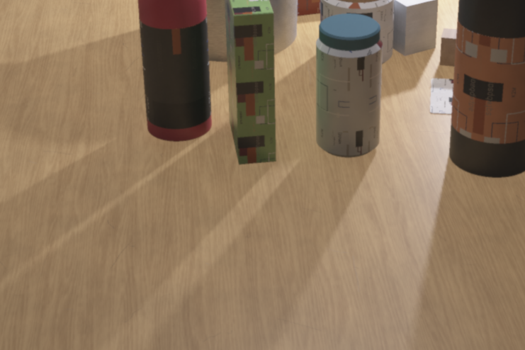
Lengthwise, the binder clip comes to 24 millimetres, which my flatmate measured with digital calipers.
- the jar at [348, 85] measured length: 147 millimetres.
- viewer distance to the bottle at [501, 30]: 1103 millimetres.
